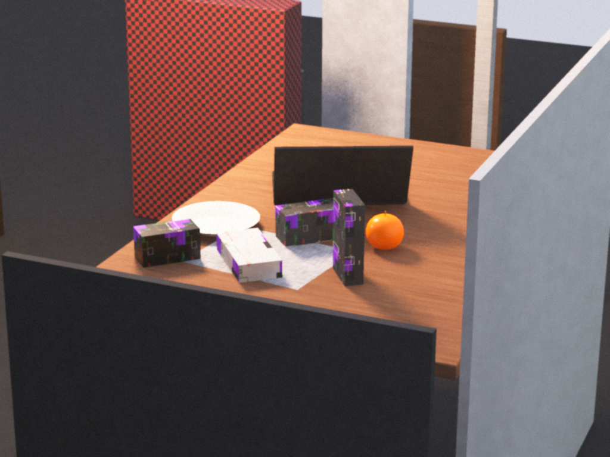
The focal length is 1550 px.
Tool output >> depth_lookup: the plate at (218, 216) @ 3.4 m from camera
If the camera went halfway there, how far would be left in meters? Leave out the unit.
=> 1.7
